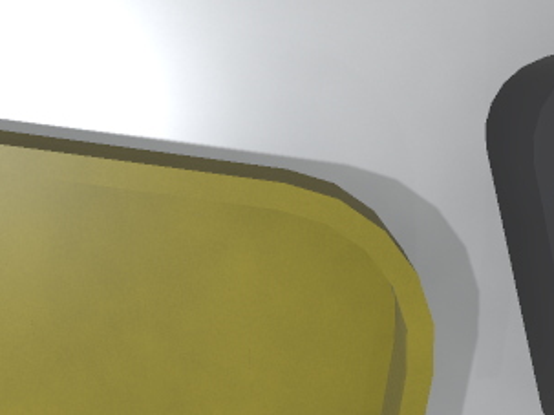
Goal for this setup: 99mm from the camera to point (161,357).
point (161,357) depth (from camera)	182mm.
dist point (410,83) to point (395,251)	47mm.
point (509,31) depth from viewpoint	163mm.
